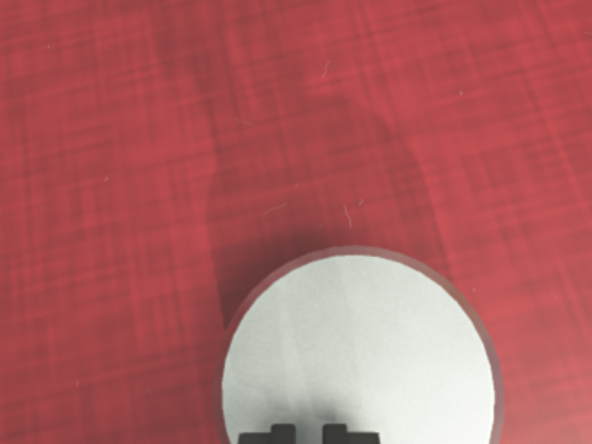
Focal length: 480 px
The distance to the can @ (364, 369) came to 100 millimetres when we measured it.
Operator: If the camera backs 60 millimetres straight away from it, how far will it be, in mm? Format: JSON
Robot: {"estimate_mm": 160}
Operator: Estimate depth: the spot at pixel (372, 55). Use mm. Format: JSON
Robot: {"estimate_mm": 151}
